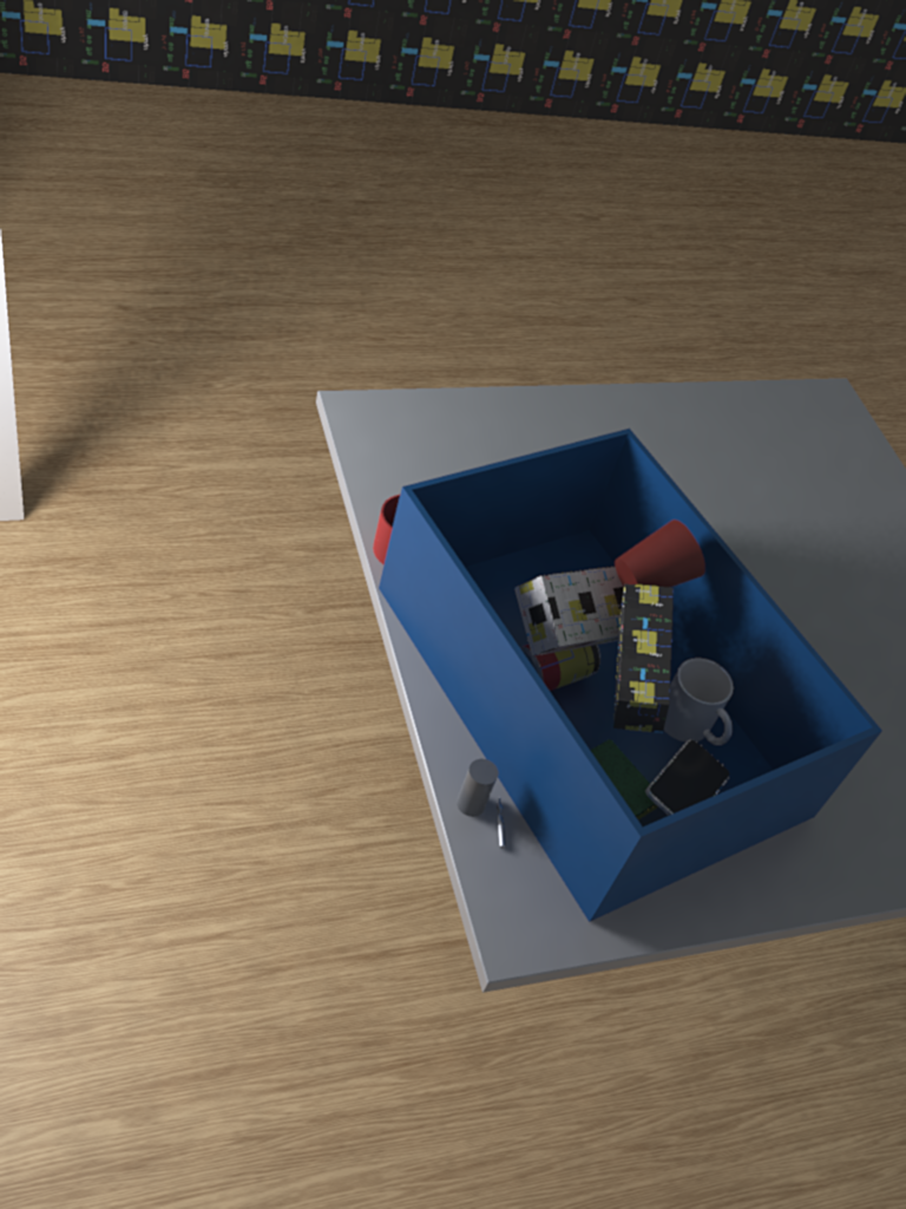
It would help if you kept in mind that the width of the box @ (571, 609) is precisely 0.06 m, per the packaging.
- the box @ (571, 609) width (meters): 0.06
